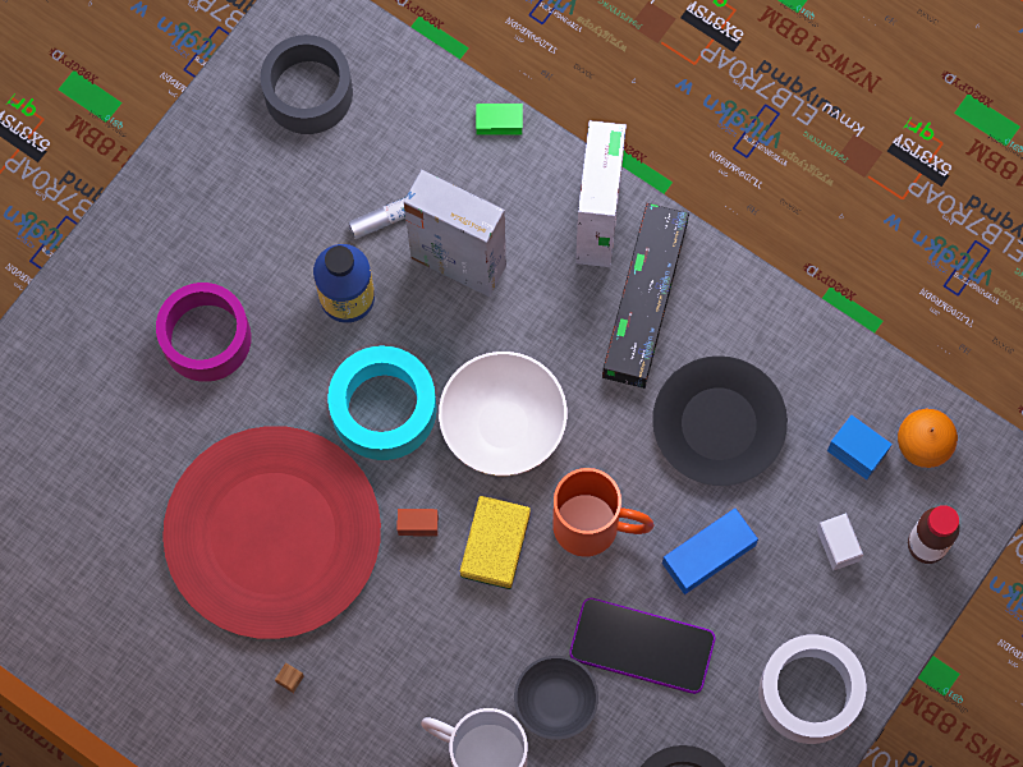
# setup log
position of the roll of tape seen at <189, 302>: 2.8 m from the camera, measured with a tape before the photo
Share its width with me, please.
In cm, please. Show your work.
Depth ≈ 280.0 cm, as given
Edge pixels: (163, 352), (243, 312)
Apparent span = sqrt((243 - 163)^2 + (352 - 312)^2) = 89 px
Focal length ≈ 2590 px
Actual span = depth * apparent span / focal length = 280.0 * 89 / 2590 = 9.6 cm
